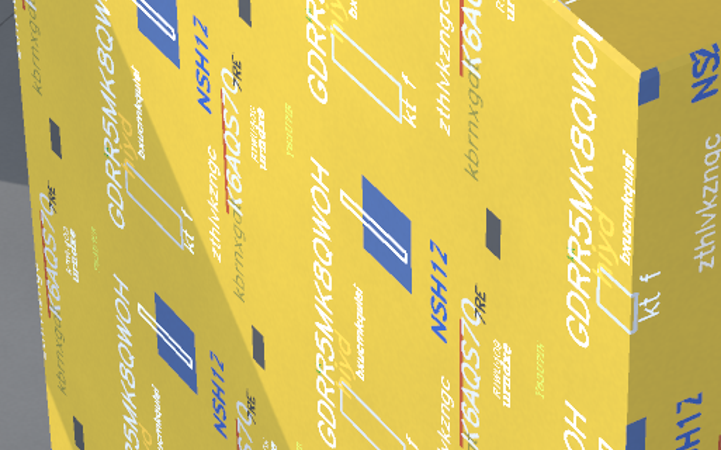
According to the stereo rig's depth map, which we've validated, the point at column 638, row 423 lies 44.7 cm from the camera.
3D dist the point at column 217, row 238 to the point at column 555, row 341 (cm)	8.7
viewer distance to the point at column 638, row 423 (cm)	44.7
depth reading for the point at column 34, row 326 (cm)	69.9
